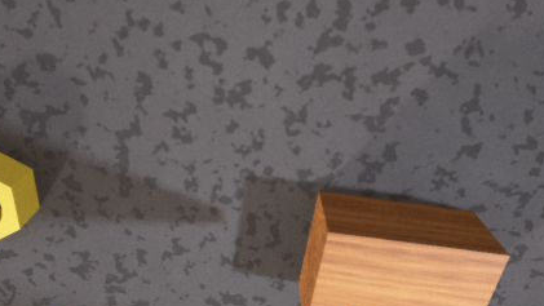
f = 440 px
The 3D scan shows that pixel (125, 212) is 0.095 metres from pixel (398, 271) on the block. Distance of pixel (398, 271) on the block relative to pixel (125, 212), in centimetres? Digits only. 9.5
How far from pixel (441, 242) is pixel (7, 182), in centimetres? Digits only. 13.7
